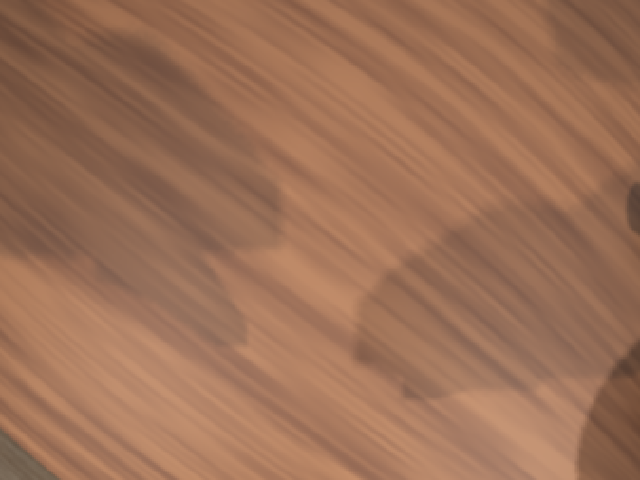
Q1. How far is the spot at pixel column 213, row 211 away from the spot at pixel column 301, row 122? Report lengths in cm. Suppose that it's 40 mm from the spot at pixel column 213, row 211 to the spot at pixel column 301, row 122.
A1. 4 cm

